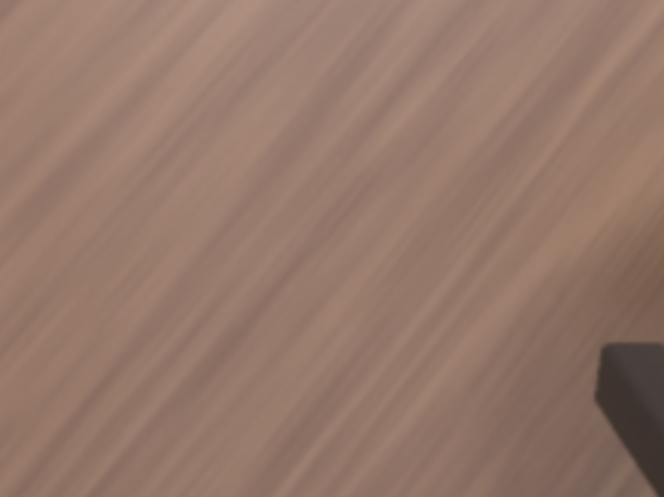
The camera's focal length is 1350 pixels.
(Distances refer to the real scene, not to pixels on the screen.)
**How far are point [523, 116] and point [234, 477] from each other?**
roughly 0.092 meters

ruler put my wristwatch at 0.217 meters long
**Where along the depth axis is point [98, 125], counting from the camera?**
roughly 0.226 meters

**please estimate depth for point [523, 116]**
roughly 0.277 meters

